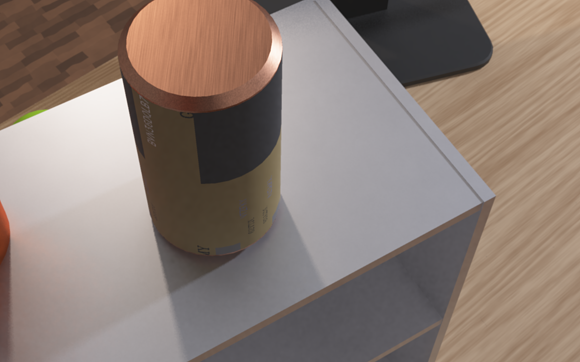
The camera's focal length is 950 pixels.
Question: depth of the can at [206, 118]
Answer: approx. 14.4 inches

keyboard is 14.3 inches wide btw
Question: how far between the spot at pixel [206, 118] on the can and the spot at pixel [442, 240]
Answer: approx. 8.8 inches

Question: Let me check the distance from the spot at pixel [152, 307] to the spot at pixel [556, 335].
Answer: approx. 16.4 inches

